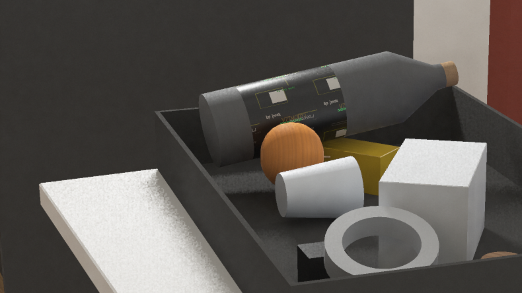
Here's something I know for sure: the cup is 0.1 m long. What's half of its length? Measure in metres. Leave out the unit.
0.05
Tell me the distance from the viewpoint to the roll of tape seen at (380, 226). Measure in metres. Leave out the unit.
1.41
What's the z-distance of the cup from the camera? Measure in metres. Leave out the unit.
1.56
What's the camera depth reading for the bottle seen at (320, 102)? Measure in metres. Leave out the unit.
1.67
